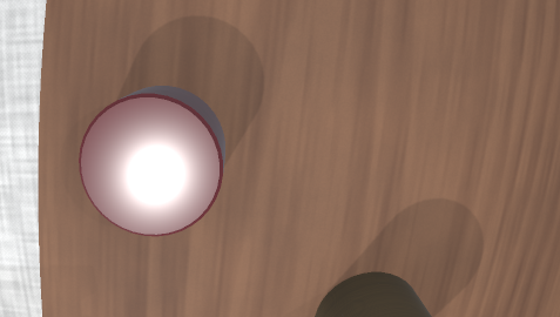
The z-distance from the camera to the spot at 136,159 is 17.6 centimeters.
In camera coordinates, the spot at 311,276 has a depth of 23 centimeters.
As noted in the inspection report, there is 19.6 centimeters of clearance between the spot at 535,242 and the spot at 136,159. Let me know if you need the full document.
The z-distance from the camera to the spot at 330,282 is 23.2 centimeters.
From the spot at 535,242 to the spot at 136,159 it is 19.6 centimeters.
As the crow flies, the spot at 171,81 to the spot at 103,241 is 7.9 centimeters.
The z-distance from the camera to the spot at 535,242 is 23.7 centimeters.
